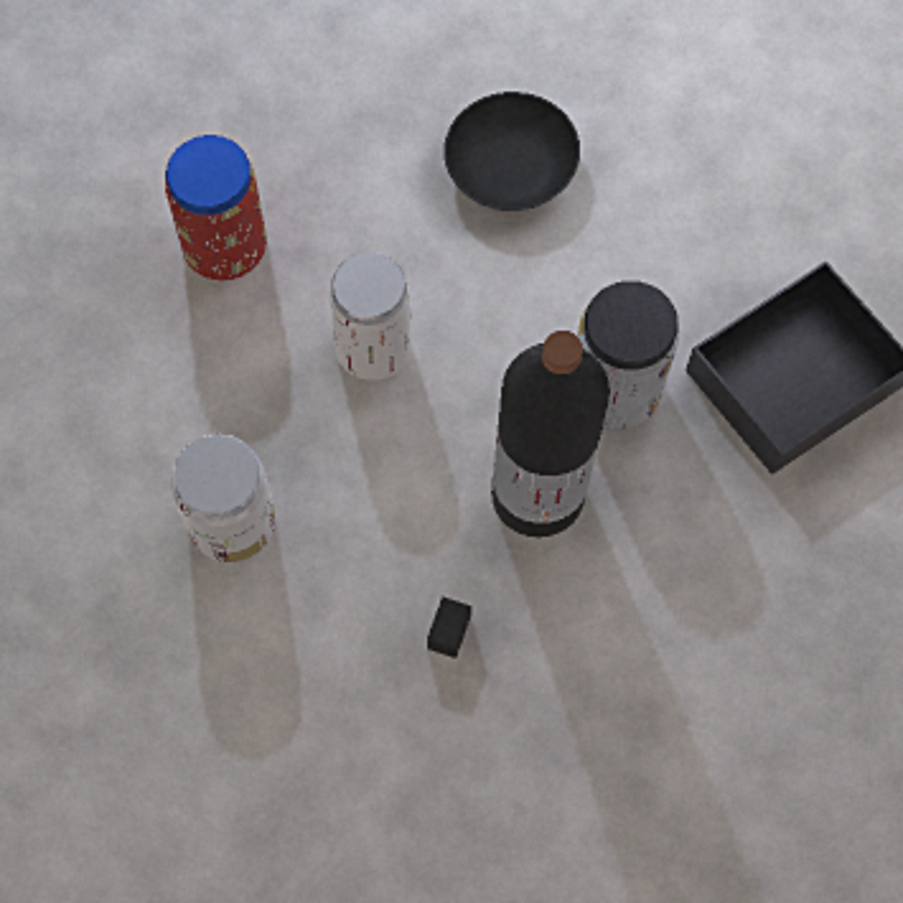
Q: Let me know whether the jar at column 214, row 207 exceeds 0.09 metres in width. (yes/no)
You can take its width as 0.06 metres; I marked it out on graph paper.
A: No
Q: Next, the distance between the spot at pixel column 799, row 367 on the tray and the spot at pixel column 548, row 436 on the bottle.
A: 0.29 metres
